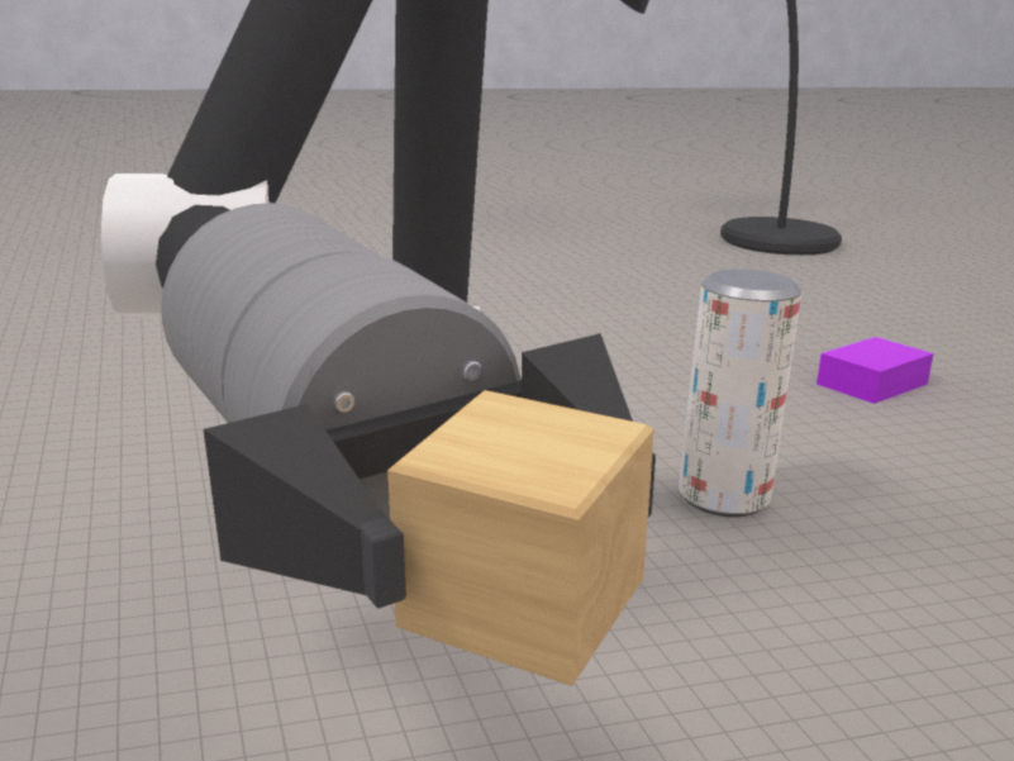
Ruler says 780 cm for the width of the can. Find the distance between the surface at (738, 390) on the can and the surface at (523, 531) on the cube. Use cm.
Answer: 41.5 cm
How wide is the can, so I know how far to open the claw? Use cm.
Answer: It looks closer to 5.2 cm, so I'd double-check that 780 cm.
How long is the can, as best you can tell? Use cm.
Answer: 13.9 cm
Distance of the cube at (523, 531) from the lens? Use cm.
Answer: 19.4 cm
